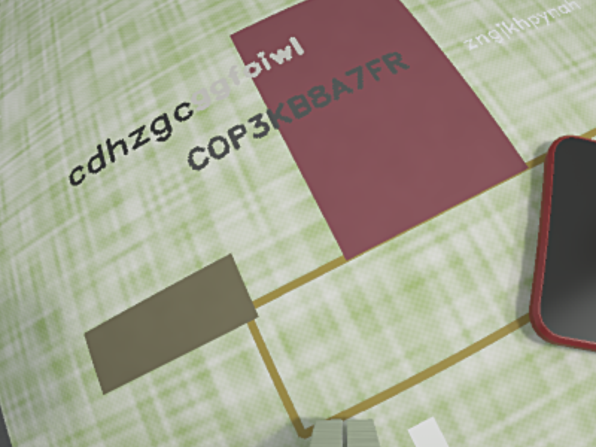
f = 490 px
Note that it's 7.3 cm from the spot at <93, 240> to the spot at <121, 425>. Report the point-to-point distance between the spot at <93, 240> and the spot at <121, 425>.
7.3 cm
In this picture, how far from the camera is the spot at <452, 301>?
approximately 14.9 cm
